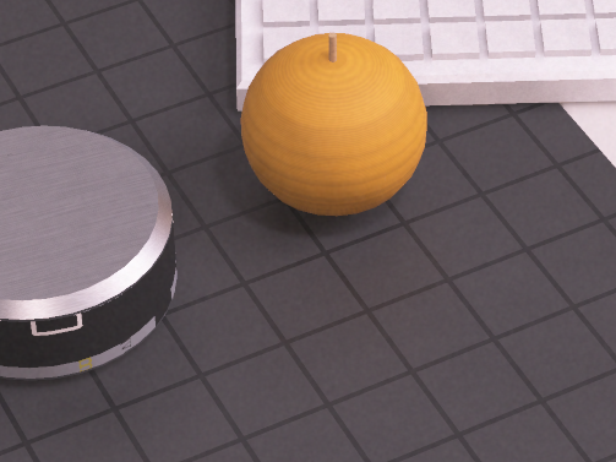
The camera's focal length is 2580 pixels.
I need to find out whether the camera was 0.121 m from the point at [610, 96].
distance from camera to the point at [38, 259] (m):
0.778
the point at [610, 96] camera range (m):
0.873
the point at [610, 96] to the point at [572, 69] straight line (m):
0.017
